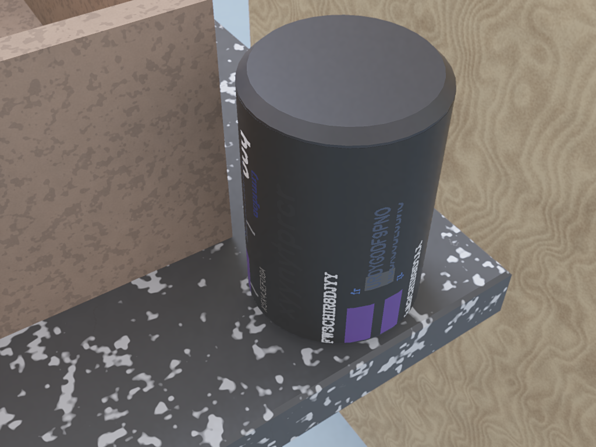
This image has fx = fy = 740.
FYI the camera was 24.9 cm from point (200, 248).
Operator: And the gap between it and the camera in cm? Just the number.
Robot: 24.9
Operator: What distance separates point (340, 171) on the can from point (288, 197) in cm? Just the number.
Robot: 1.7
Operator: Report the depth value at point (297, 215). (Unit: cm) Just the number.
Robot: 18.5
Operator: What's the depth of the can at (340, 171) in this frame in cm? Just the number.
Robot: 17.1
